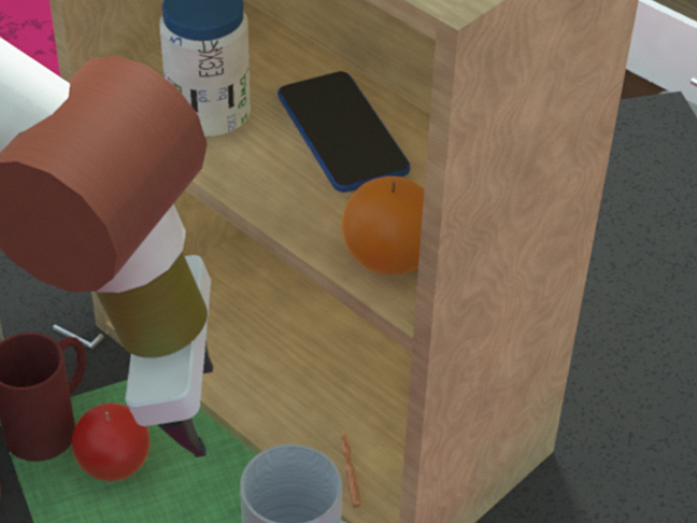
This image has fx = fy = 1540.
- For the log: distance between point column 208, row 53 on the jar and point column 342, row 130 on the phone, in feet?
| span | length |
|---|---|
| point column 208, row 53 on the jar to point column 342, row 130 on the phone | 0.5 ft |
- 0.5 ft.
